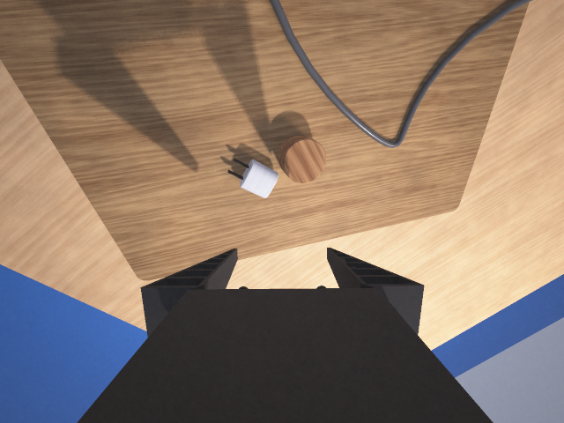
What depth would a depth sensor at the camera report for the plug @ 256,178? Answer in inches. 7.4 inches.
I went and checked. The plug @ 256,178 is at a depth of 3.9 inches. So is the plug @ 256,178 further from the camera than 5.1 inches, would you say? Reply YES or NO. NO.
